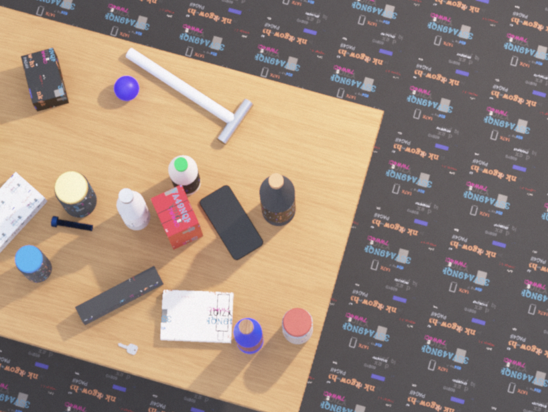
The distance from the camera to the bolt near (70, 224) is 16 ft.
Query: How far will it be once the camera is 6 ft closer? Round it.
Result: 10 ft
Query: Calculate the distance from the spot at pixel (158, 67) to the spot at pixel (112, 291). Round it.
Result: about 2 ft
